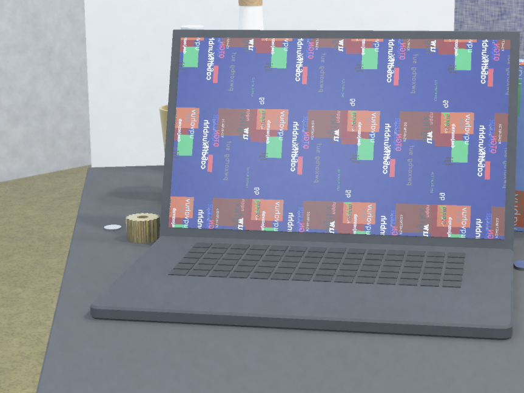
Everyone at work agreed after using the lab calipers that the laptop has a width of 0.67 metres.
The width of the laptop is 0.67 metres.
